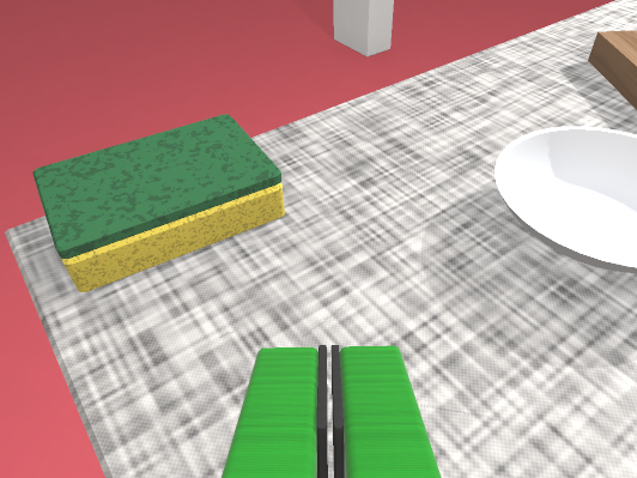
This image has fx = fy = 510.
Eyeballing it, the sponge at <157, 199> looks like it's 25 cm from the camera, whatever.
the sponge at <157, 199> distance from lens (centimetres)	20
